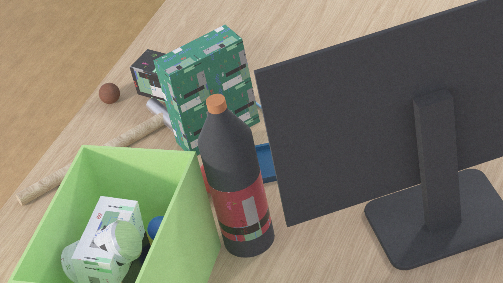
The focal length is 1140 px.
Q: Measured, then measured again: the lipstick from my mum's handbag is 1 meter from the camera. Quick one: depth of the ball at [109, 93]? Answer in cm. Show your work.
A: Physical size ≈ 4.1 cm
Endpoints: (98, 93), (119, 93)
Size in the image = 119 − 98 = 21 px
Distance from the camera = focal length × physical size / size in the image = 1140 × 4.1 / 21 = 222.6 cm
